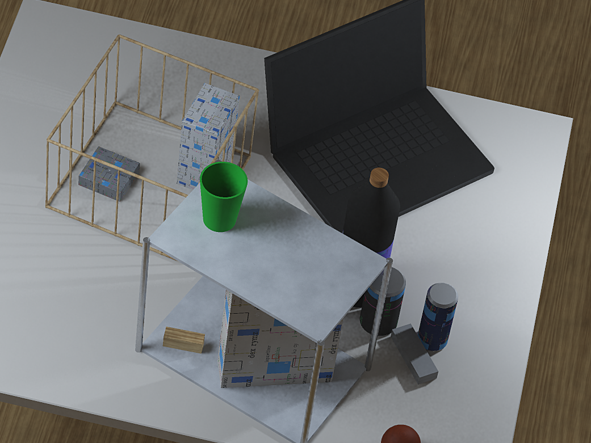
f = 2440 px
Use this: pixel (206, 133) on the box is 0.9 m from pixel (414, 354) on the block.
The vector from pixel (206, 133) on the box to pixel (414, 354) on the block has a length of 0.9 m.
